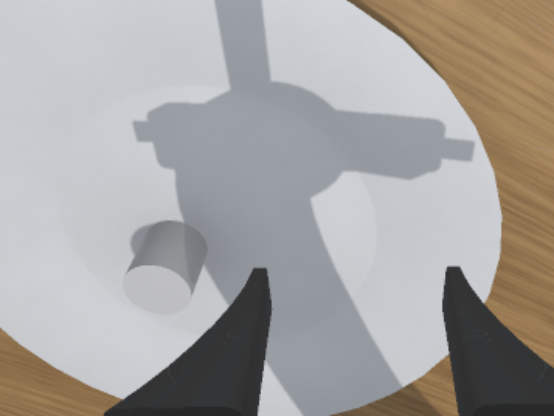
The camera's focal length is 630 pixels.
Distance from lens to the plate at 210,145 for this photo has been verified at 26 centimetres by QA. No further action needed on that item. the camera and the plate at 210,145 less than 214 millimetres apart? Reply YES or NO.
NO
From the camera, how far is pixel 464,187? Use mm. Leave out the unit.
240
